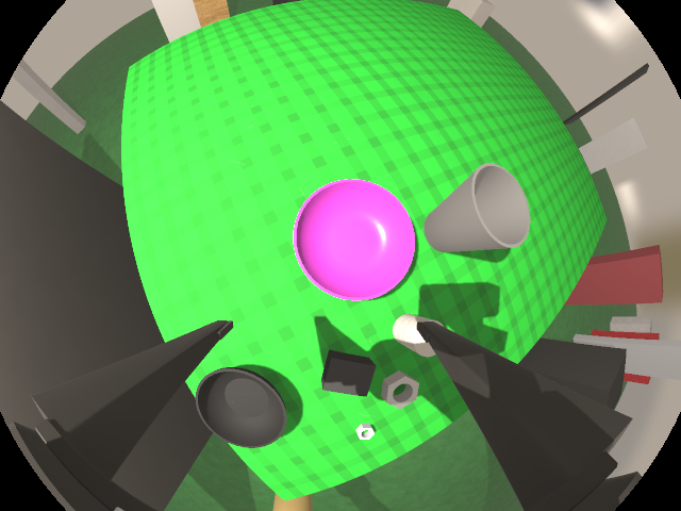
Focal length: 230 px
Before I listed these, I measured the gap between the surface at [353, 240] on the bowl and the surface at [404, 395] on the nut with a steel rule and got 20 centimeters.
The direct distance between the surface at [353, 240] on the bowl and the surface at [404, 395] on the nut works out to 20 centimeters.
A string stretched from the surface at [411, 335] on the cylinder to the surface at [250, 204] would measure 22.8 centimeters.
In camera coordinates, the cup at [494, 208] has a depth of 22 centimeters.
